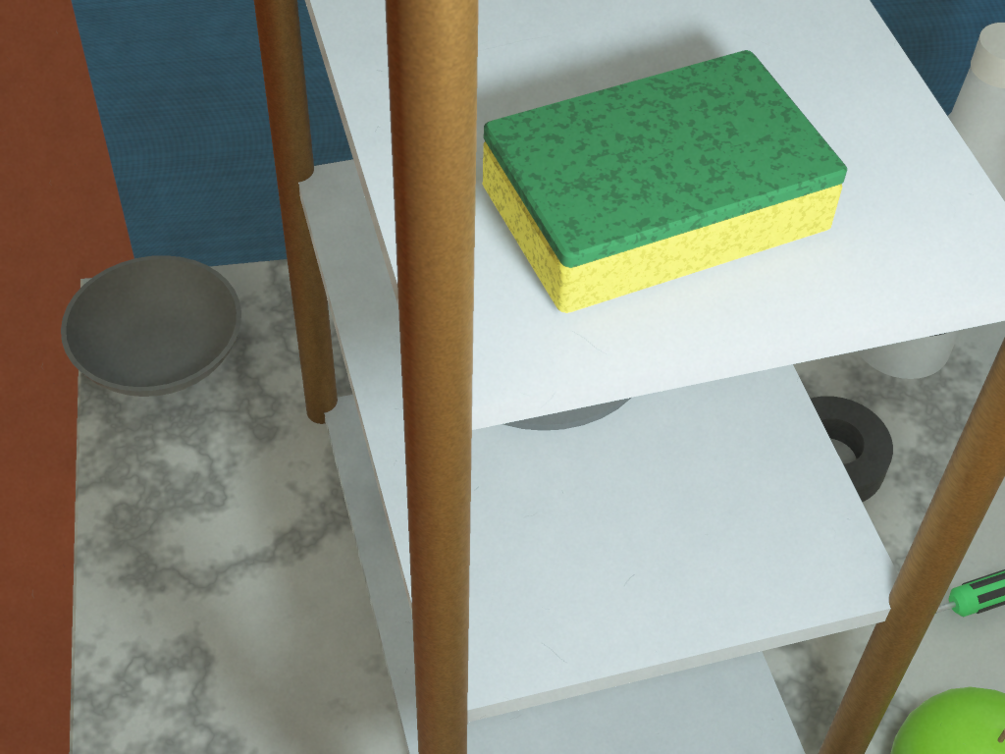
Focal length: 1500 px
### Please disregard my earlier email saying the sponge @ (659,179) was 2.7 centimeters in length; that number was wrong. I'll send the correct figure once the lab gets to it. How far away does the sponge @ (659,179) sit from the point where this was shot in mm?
427

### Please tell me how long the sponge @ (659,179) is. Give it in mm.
95

